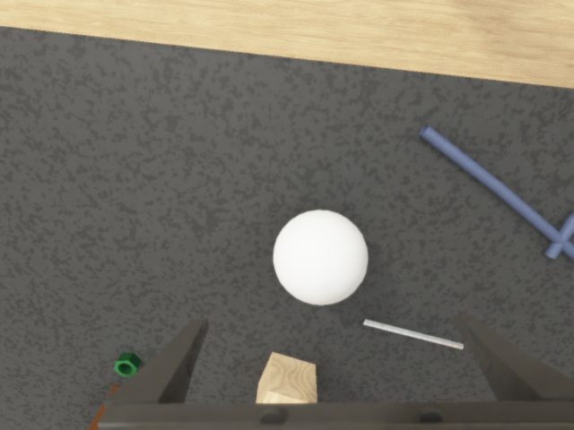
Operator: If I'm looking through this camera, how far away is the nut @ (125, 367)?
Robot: 21.6 centimetres.
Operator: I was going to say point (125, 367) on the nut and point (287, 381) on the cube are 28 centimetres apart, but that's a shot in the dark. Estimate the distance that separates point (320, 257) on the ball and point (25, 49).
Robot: 15.5 centimetres.
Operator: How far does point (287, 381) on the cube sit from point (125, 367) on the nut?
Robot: 10.3 centimetres.
